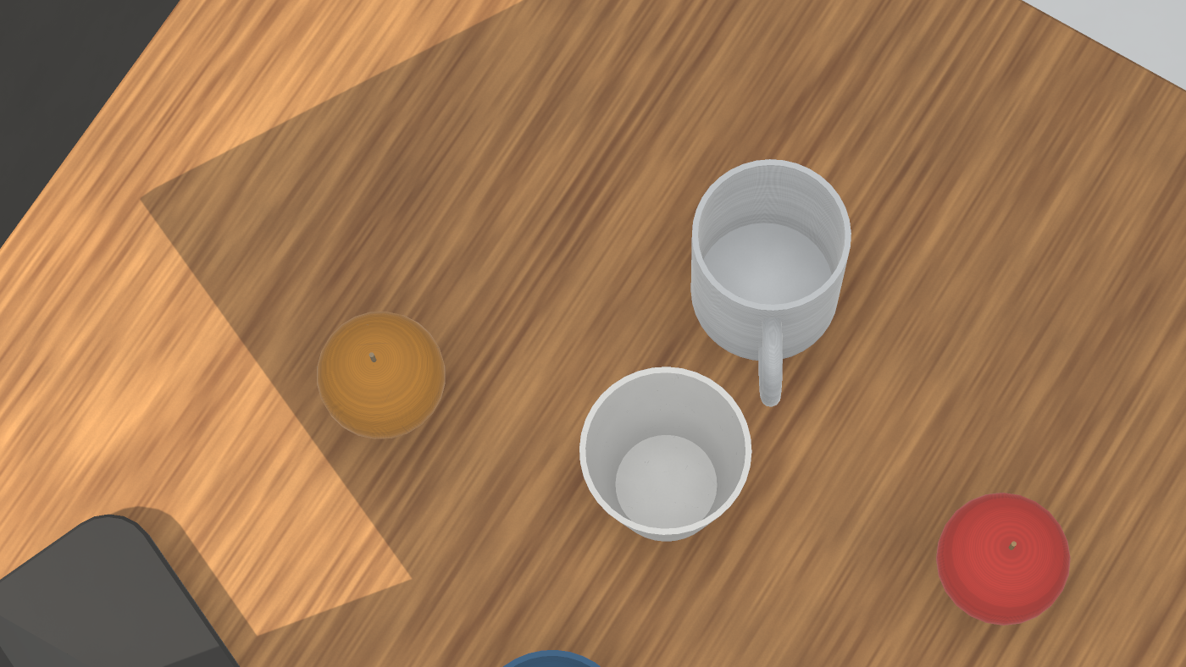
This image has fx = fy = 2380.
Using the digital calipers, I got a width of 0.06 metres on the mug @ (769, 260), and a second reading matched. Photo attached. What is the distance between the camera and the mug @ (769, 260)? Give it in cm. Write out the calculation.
True size ≈ 6.0 cm (as stated)
Opposite edges: (691, 263), (838, 297)
Size in the image = √((838 - 691)² + (297 - 263)²) = 151 px
Distance = focal length × true size / size in the image = 2380 × 6.0 / 151 = 94.6 cm
